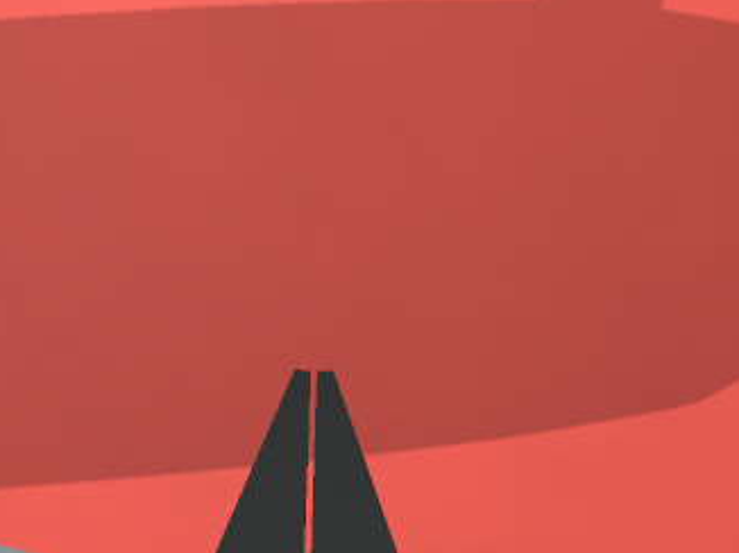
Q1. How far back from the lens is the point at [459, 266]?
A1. approx. 12.6 centimeters

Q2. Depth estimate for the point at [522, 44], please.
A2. approx. 10.2 centimeters

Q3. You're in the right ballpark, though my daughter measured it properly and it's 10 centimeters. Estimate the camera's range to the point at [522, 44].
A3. 10 centimeters

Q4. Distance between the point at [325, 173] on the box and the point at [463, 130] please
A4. approx. 2.4 centimeters

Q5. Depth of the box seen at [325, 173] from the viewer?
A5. approx. 11.1 centimeters

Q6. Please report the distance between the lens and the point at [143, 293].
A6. approx. 12.5 centimeters

